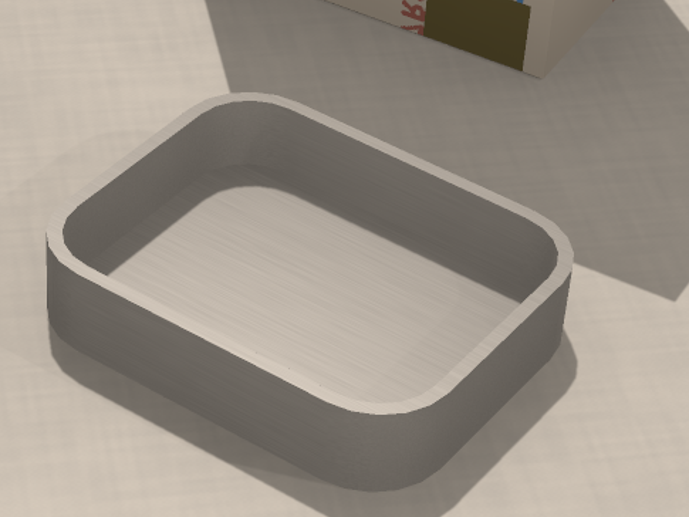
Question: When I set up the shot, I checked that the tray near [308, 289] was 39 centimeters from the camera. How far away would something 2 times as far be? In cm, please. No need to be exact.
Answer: 78 centimeters

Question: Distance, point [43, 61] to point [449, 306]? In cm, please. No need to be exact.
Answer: 9 centimeters

